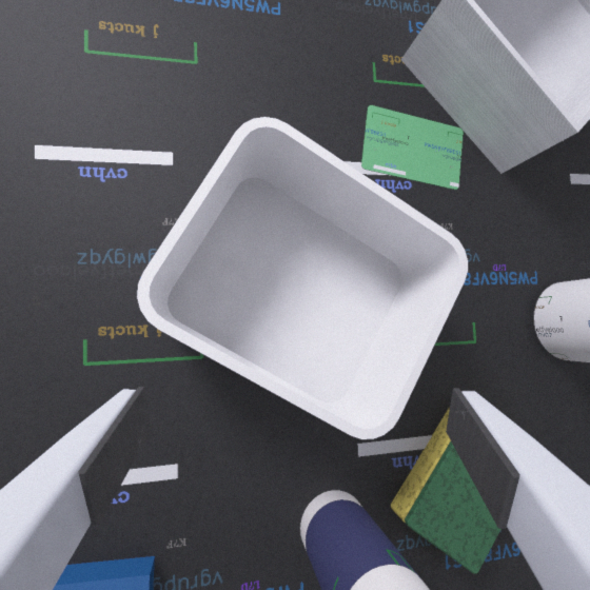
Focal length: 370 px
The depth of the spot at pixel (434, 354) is 11.5 inches.
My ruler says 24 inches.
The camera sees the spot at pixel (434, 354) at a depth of 24 inches.
